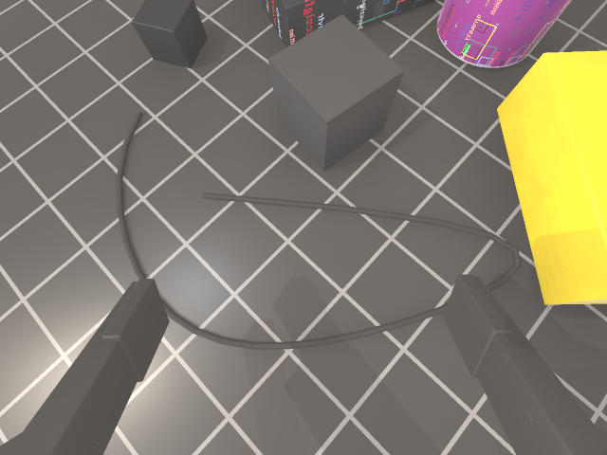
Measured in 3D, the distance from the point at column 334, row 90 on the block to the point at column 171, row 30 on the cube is 4.6 inches.
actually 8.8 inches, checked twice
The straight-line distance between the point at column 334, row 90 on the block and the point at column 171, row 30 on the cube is 8.8 inches.
